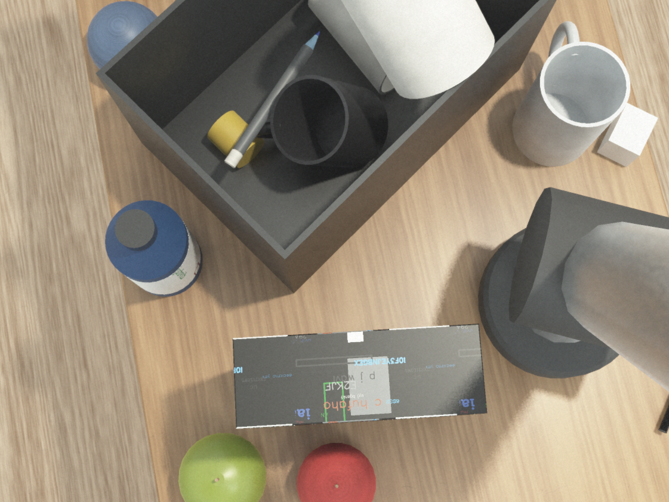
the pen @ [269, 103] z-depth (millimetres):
769
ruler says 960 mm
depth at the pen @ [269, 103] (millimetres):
960
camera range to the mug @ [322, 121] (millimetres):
1029
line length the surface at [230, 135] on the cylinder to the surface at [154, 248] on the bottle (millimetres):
189
